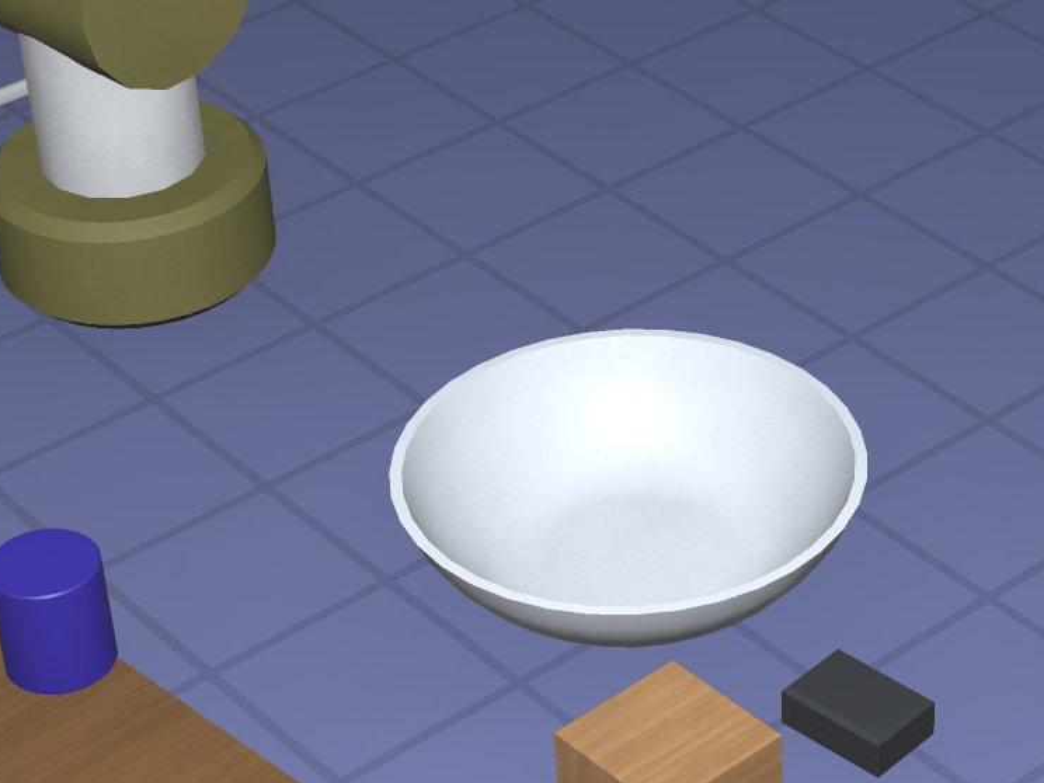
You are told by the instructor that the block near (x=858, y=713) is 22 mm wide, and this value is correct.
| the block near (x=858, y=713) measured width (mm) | 22 |
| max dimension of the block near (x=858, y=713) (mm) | 31 |
